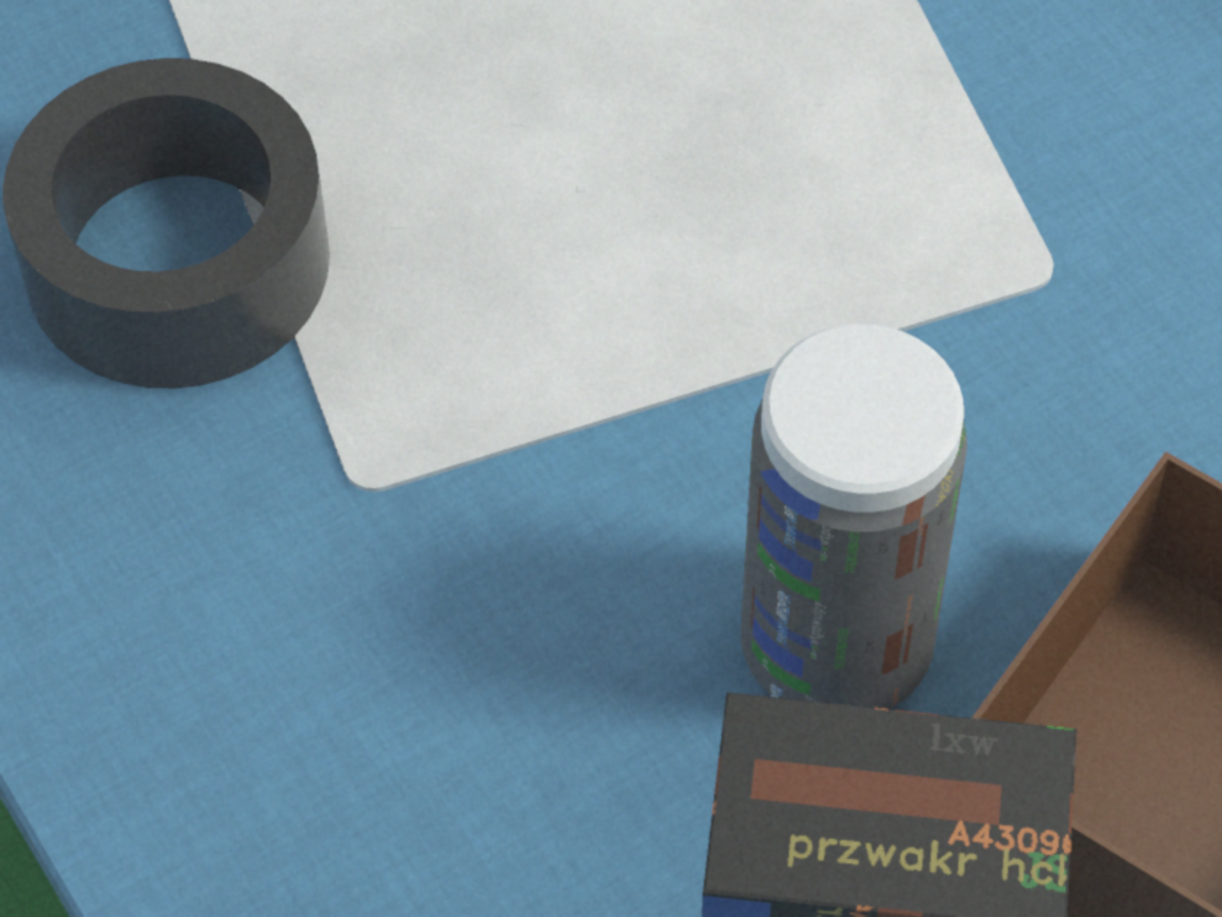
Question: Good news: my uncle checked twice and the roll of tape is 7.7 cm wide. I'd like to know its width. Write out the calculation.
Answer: Real span ≈ 7.7 cm (given)
So the width is 7.7 cm.
